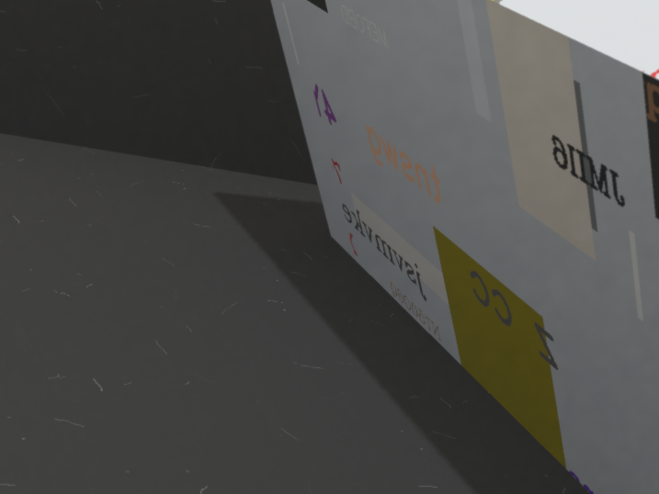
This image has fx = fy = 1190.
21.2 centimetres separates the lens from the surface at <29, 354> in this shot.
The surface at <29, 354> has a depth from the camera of 21.2 centimetres.
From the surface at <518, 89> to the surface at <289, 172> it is 18.3 centimetres.
